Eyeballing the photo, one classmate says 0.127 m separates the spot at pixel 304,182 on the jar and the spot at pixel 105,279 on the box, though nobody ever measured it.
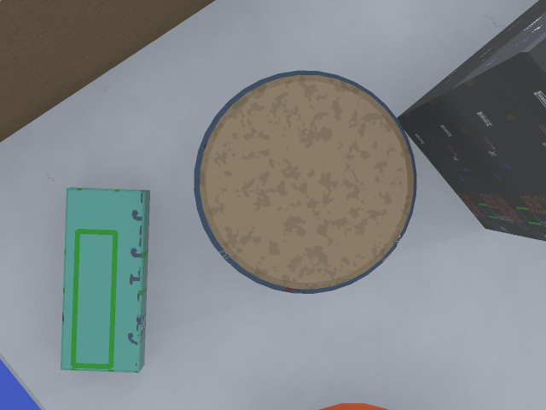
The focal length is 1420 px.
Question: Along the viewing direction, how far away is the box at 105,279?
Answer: 0.542 m

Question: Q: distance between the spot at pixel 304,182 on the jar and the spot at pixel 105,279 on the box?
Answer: 0.15 m

